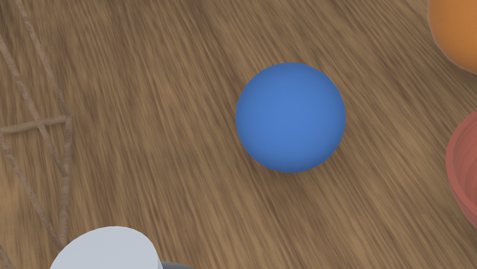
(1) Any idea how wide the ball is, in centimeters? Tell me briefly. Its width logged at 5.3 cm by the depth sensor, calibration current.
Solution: You said it's 5.3 cm.
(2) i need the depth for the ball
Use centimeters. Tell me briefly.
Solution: 33.5 cm.
